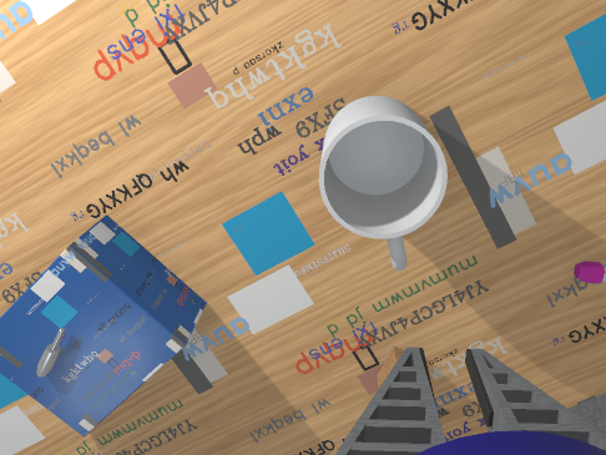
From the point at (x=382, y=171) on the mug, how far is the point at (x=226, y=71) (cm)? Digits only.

13.1

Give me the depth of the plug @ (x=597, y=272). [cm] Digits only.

40.9

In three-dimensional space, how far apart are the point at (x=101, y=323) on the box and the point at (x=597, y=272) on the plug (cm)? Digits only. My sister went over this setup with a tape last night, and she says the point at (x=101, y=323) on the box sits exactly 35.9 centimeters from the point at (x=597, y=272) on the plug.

35.9

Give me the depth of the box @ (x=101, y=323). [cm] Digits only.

39.6

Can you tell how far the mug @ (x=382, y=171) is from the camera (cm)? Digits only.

40.4

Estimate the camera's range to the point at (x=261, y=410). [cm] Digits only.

49

